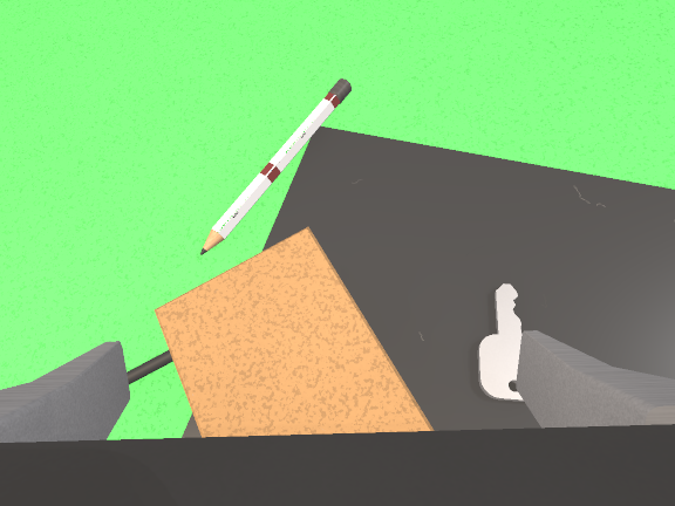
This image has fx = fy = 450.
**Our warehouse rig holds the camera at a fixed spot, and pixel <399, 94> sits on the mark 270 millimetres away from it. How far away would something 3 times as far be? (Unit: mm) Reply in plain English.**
That comes to 810 millimetres.

